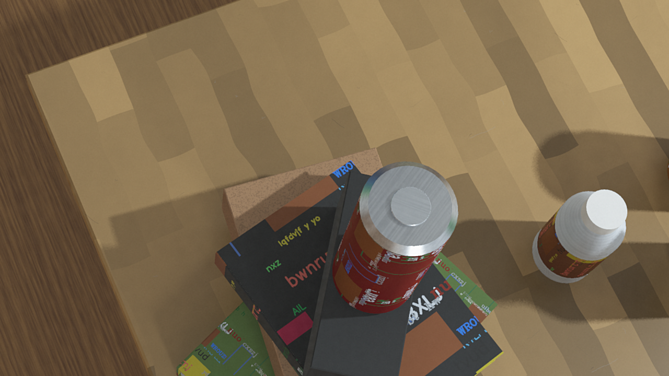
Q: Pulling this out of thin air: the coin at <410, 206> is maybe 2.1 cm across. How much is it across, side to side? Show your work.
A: Distance from the camera ~ 64.6 cm
Endpoints: (392, 197), (428, 215)
Apparent size = sqrt((428 - 392)**2 + (215 - 197)**2) = 40 px
Focal length ~ 1230 px
Actual size = distance from the camera * apparent size / focal length = 64.6 * 40 / 1230 = 2.1 cm
